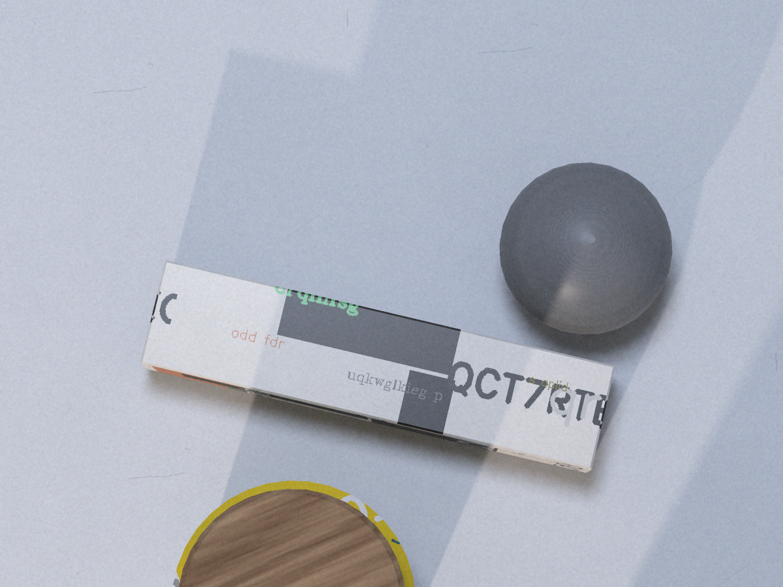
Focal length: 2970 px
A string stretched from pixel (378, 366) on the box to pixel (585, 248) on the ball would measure 94 mm.
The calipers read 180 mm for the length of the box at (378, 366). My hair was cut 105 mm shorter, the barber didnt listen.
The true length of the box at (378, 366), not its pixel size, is 180 mm.
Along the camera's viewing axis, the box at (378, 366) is 1156 mm out.
